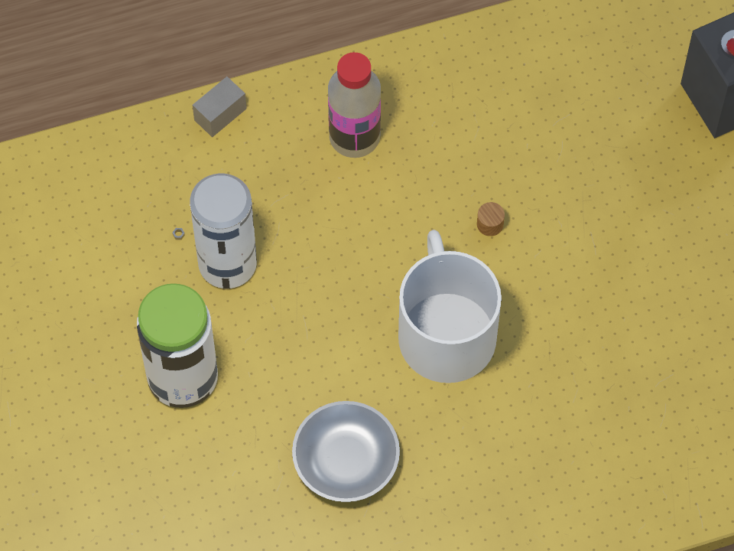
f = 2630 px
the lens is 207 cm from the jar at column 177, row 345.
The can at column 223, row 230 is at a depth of 213 cm.
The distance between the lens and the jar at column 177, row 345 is 207 cm.
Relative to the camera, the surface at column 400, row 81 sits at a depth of 232 cm.
